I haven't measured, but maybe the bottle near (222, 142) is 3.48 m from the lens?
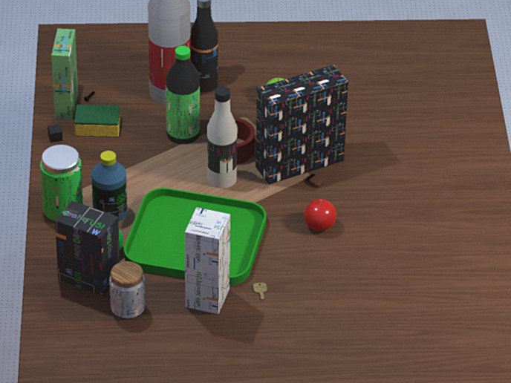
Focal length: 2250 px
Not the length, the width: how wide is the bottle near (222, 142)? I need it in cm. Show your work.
Distance from the camera: about 449.5 cm
Edges: (207, 137), (236, 137)
Size in pixels = 236 - 207 = 29 px
Physical size = distance from the camera * size in pixels / focal length = 449.5 * 29 / 2250 = 5.8 cm
